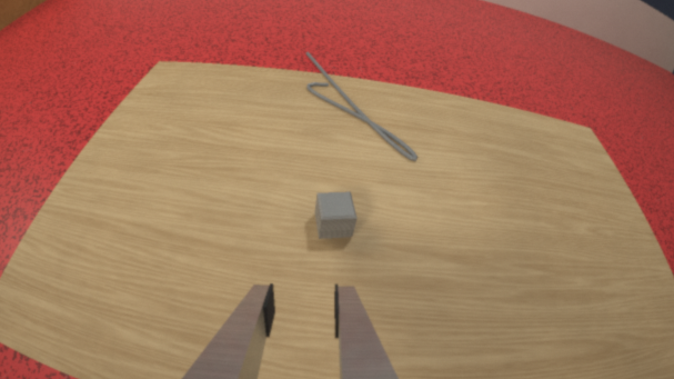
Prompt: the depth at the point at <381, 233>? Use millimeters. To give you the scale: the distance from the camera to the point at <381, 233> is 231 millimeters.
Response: 231 millimeters

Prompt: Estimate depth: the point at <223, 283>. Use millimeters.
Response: 192 millimeters

